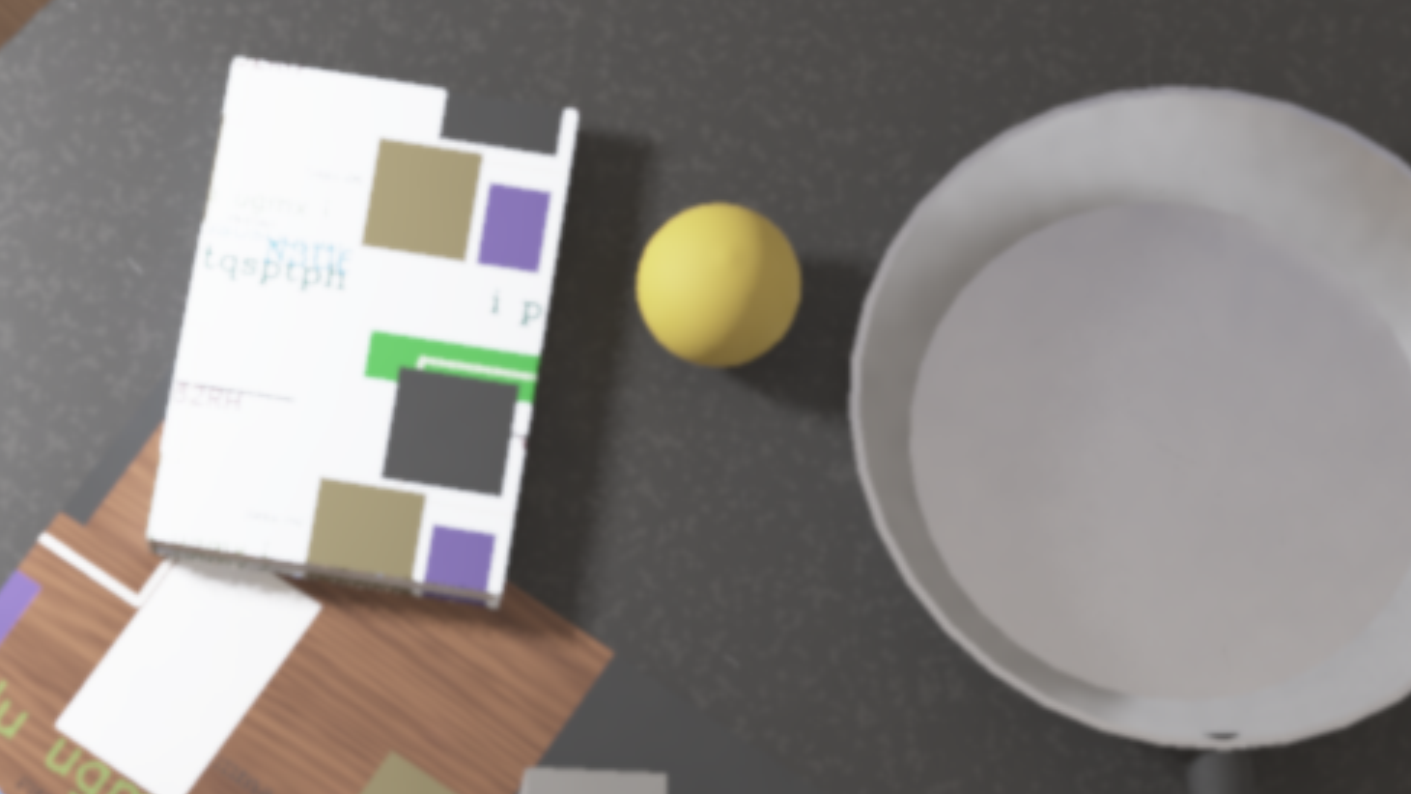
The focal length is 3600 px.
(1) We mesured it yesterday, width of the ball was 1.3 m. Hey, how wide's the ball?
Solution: That 1.3 m doesn't fit this picture. I'd estimate 0.05 m.
